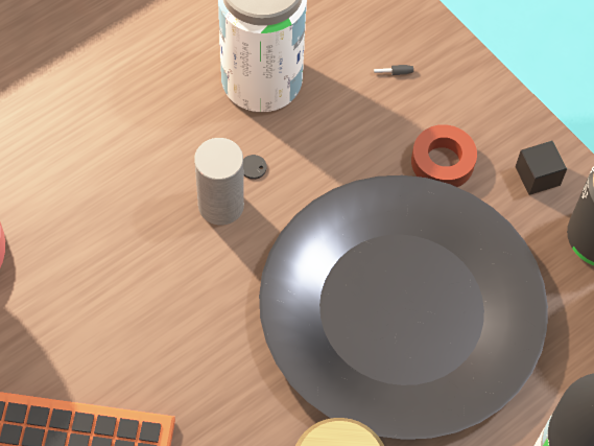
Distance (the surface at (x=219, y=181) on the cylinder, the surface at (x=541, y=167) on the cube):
30 cm.
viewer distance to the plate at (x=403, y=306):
121 cm.
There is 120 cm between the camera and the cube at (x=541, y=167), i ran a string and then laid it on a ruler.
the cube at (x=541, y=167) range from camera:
120 cm.
